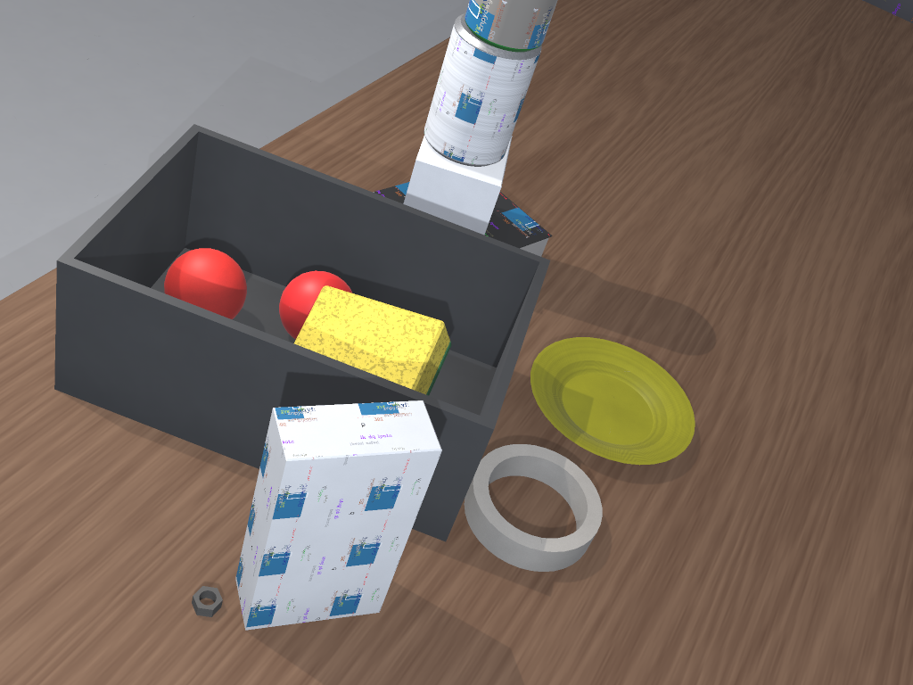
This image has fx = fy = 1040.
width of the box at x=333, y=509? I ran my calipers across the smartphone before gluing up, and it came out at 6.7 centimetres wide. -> 9.5 centimetres
